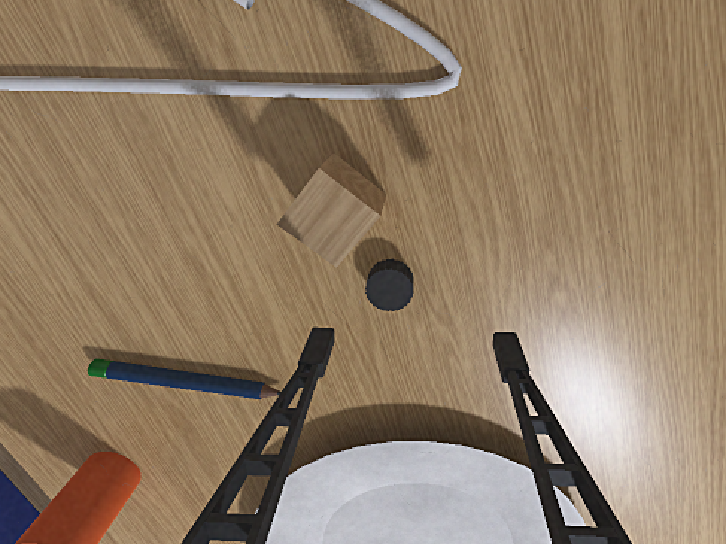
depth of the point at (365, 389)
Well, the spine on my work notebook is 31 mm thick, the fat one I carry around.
278 mm

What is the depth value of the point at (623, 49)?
168 mm

